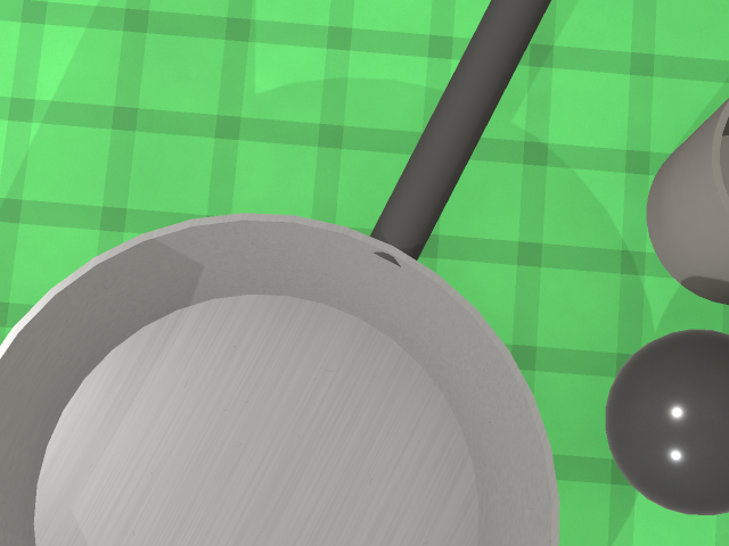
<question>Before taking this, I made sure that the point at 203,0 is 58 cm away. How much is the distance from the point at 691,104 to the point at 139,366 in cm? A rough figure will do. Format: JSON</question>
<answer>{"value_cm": 27}</answer>
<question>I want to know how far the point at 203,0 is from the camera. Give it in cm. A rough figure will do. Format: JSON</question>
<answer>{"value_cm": 58}</answer>
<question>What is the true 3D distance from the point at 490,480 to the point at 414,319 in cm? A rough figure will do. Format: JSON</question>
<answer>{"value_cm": 7}</answer>
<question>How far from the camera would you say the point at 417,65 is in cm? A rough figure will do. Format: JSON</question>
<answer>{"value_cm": 58}</answer>
